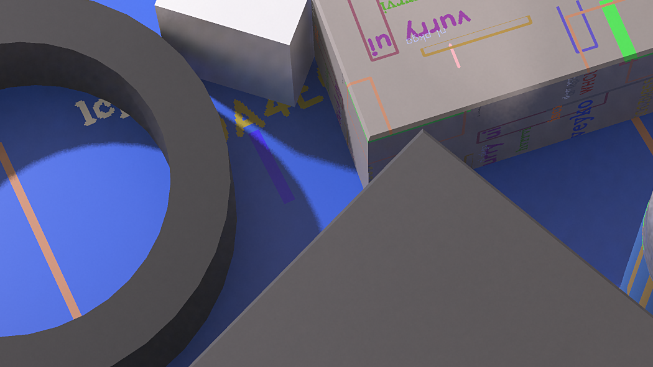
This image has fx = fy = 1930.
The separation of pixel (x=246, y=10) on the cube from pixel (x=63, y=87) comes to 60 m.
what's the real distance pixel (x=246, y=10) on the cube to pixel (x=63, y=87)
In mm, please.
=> 60 m can't be right. It looks like about 60 millimetres.
